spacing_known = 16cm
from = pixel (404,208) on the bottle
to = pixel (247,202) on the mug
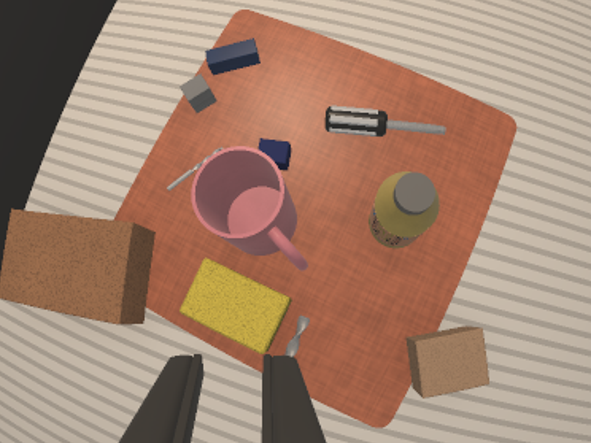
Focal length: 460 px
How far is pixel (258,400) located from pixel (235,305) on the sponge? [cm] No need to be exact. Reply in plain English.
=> Between pixel (235,305) on the sponge and pixel (258,400), the distance is 9cm.
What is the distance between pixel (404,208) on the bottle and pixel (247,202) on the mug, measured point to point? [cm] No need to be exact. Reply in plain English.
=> Taking depth into account, pixel (404,208) on the bottle and pixel (247,202) on the mug are 16cm apart.
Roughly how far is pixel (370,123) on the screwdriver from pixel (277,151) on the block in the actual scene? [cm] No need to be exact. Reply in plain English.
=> A string stretched from pixel (370,123) on the screwdriver to pixel (277,151) on the block would measure 8cm.
